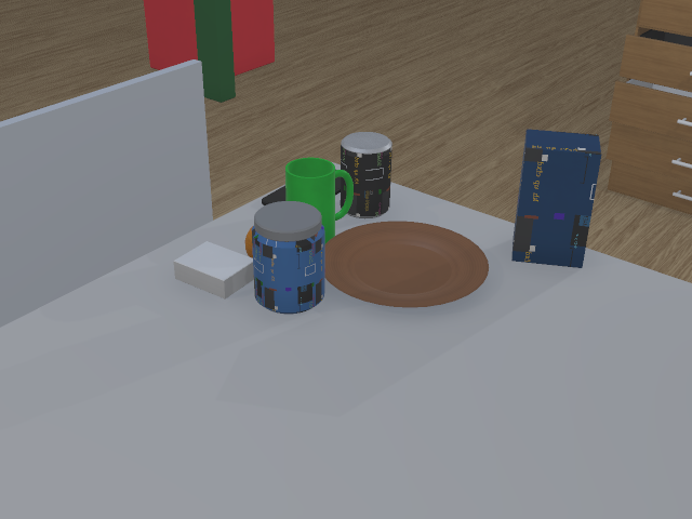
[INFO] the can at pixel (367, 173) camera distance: 126.5 cm.
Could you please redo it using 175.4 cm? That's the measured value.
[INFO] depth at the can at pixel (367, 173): 175.4 cm.
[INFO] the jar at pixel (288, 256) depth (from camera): 144.1 cm.
